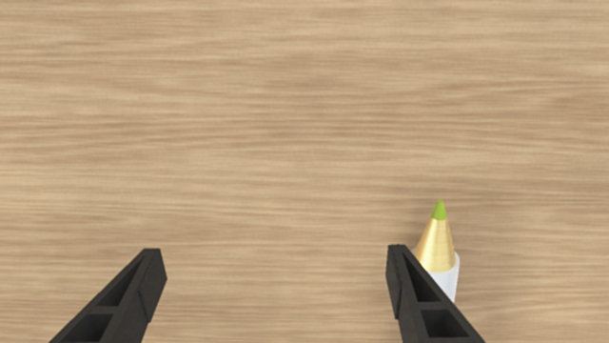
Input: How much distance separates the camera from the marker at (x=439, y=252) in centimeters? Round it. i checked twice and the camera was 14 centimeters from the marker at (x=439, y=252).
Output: 14
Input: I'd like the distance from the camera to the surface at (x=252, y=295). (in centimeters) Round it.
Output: 17
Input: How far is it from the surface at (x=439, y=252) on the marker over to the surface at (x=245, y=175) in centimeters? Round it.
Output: 7
